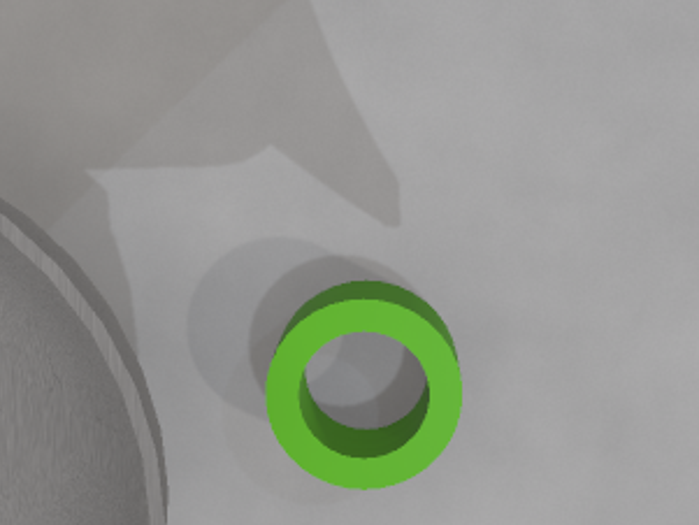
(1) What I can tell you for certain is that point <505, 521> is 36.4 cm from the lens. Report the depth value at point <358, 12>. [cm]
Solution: 32.9 cm
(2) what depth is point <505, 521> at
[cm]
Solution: 36.4 cm
